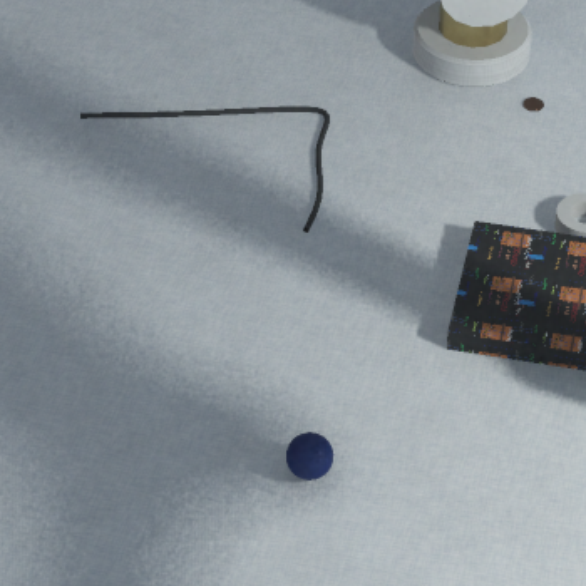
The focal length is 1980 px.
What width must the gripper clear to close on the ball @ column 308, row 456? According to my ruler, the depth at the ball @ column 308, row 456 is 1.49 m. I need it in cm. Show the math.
Distance from the camera ≈ 149.0 cm (as stated)
Edges: (287, 456), (332, 456)
Size in pixels = 332 − 287 = 45 px
Physical size = distance from the camera × size in pixels ÷ focal length = 149.0 × 45 ÷ 1980 = 3.4 cm
